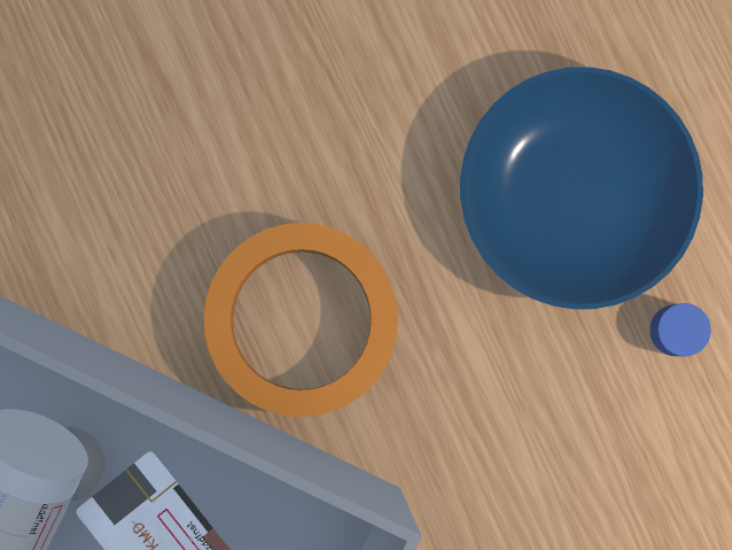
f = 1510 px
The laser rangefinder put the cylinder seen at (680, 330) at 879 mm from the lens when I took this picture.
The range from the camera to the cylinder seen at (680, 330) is 879 mm.
